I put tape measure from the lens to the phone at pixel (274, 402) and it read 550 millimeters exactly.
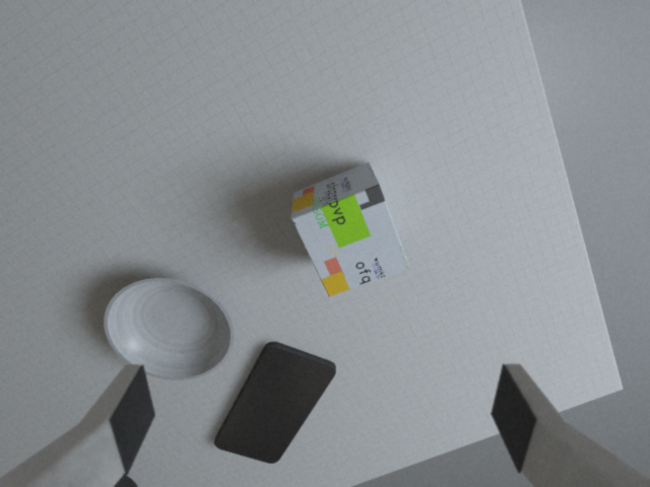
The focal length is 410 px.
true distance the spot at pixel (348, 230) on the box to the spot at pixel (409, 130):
124 millimeters
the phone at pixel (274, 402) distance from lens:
550 millimeters
